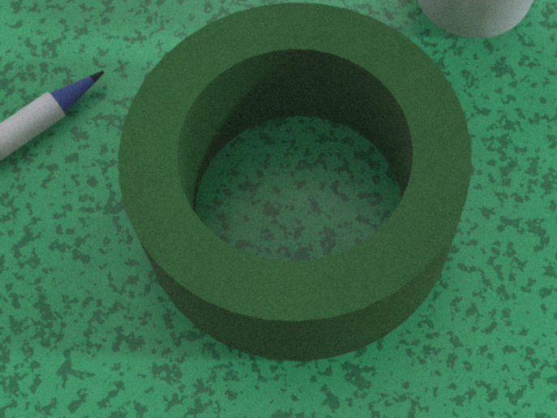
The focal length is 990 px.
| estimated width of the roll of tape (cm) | 11 |
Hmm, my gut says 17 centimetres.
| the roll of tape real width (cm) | 11 |
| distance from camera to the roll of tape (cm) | 35 |
